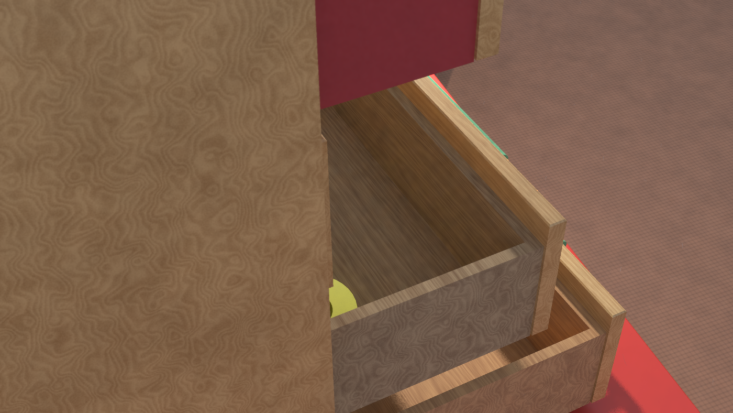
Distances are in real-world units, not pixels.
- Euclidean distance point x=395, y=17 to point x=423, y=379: 262 mm.
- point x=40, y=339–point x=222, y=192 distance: 96 mm.
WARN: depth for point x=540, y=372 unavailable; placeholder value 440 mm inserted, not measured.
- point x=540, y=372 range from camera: 662 mm.
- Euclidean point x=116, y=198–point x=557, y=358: 378 mm.
